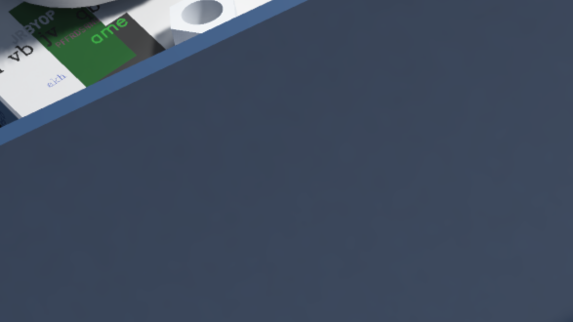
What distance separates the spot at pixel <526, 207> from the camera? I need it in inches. 43.6 inches
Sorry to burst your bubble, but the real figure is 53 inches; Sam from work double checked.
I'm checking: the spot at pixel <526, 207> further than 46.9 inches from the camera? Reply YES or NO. YES
